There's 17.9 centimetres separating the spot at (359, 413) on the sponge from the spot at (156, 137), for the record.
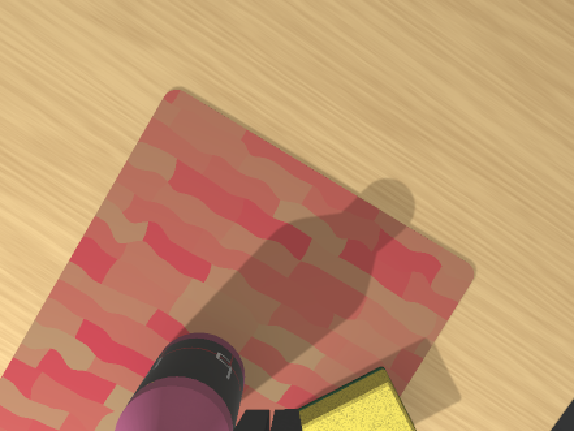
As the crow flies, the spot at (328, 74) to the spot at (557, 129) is 12.8 centimetres.
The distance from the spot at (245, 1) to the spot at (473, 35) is 12.2 centimetres.
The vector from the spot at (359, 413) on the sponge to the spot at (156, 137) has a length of 17.9 centimetres.
